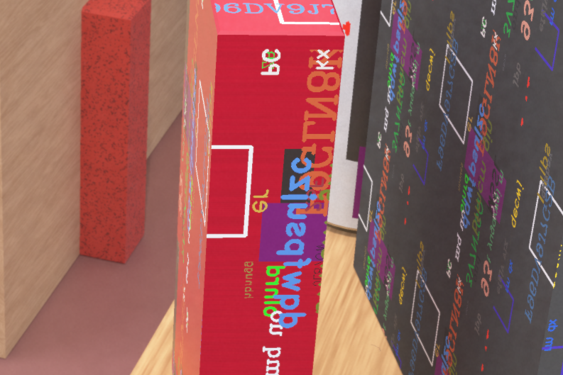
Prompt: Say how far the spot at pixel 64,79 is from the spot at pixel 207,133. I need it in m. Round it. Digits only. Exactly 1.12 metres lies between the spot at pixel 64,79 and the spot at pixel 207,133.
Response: 1.12

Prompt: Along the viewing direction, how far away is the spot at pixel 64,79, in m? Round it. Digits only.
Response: 1.46

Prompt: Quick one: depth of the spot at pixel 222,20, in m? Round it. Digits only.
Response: 0.34

